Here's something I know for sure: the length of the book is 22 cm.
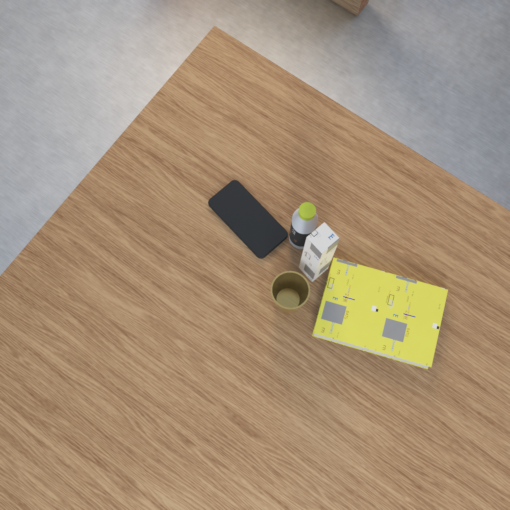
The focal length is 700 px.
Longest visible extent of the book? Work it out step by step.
True span = 22.0 cm (from the question)
There's nothing to calculate: the length is 22.0 cm.
